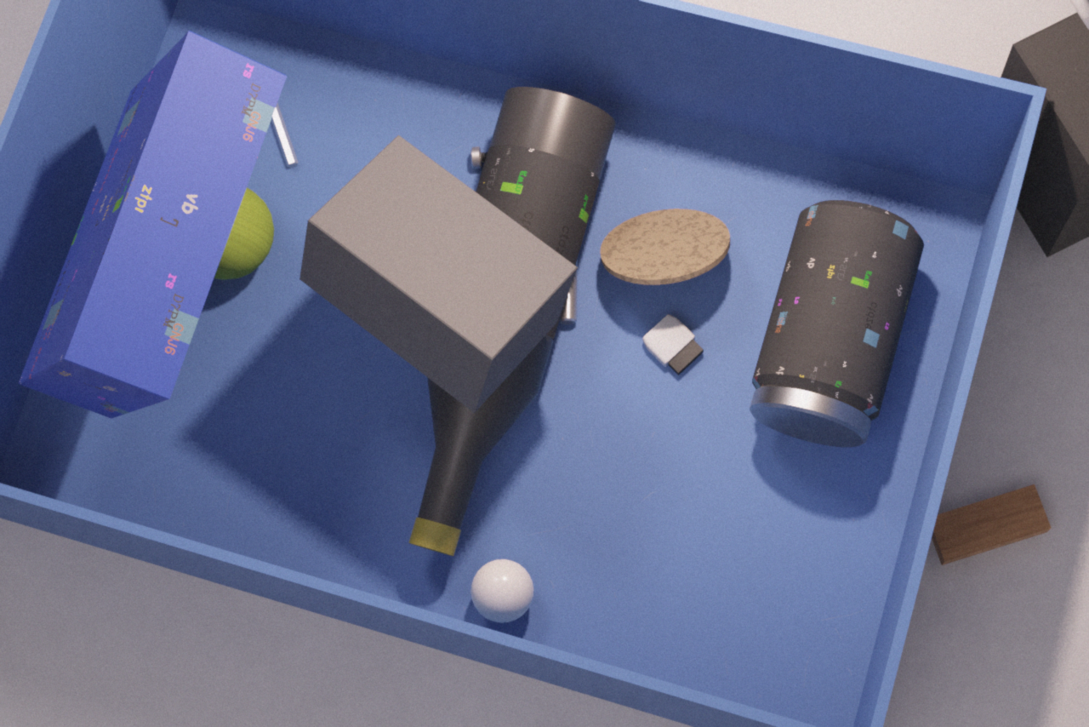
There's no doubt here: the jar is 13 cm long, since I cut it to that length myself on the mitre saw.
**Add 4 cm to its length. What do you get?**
17 cm.

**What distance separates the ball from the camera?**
99.2 cm.

